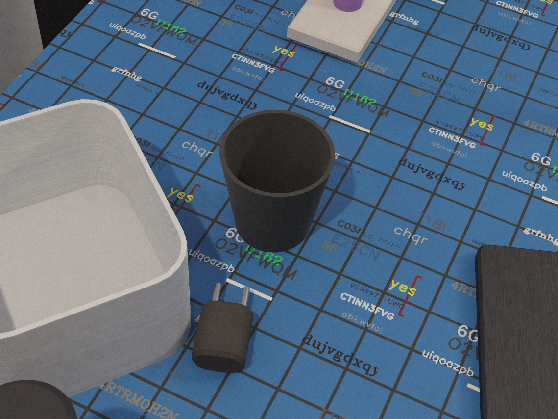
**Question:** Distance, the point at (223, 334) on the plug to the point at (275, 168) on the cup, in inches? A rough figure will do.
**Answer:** The distance is about 5 inches.

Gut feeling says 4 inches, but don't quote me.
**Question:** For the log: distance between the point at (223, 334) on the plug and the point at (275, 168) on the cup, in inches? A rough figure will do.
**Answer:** Close to 5 inches.

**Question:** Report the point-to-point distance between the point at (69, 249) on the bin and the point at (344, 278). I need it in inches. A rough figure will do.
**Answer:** The distance is about 7 inches.

